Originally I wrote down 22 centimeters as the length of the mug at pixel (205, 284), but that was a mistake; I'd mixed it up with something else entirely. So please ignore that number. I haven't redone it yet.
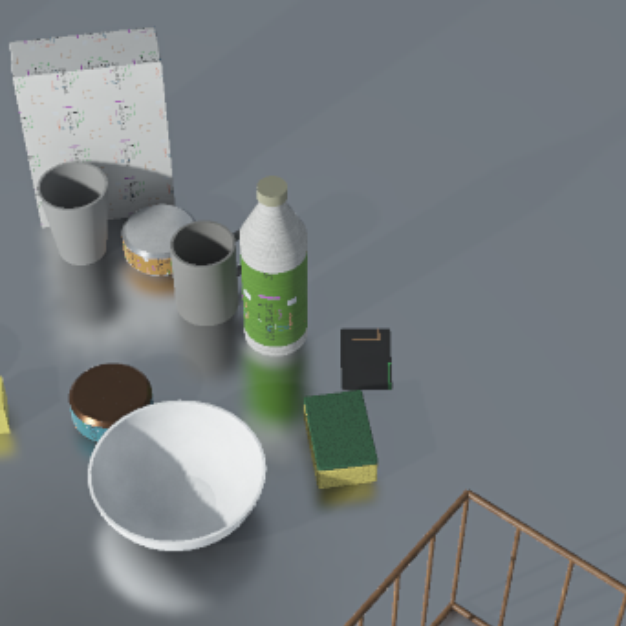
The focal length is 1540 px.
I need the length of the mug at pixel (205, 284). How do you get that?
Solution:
Depth ≈ 165.9 cm
Opposite edges: (203, 220), (209, 324)
Apparent size = sqrt((209 - 203)^2 + (324 - 220)^2) = 104 px
Physical size = depth * apparent size / focal length = 165.9 * 104 / 1540 = 11.2 cm
